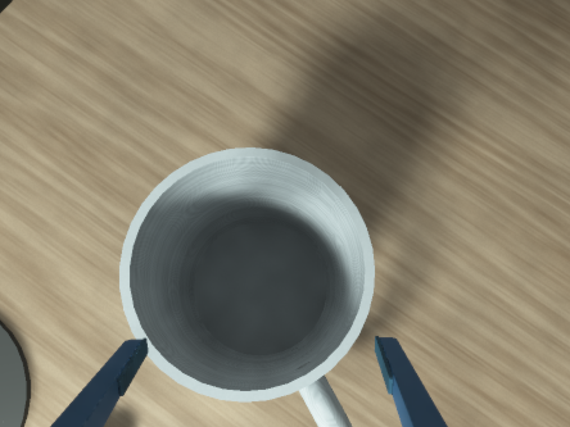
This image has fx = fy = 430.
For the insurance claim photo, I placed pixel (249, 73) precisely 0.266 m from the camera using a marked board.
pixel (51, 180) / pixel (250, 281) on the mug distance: 0.128 m.
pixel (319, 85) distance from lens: 0.265 m.
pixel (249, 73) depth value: 0.266 m.
